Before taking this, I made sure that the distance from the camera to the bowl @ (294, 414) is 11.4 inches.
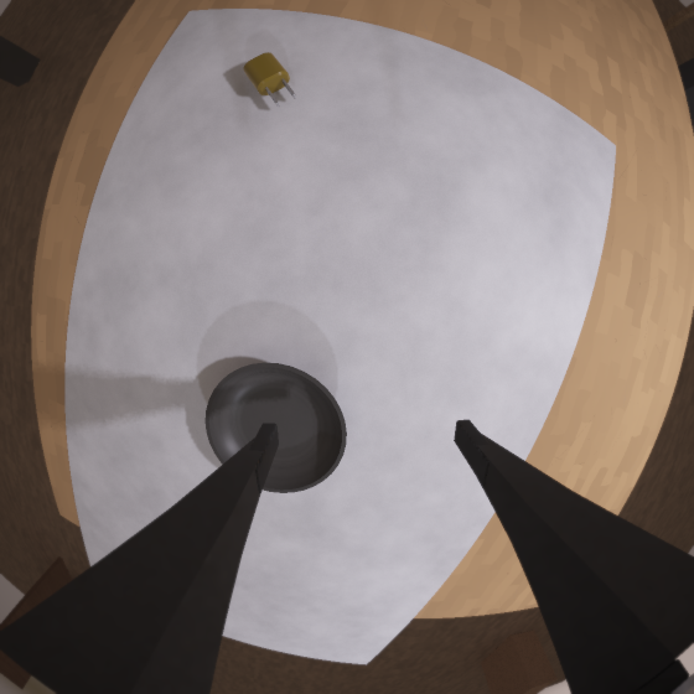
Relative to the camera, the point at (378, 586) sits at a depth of 13.6 inches.
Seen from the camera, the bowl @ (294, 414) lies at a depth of 11.4 inches.
